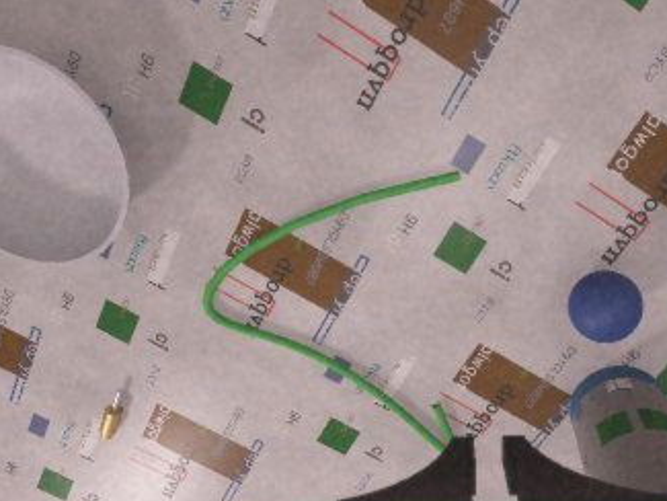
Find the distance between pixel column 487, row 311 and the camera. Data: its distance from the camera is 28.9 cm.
28.9 cm
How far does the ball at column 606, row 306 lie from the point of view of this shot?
23.1 cm
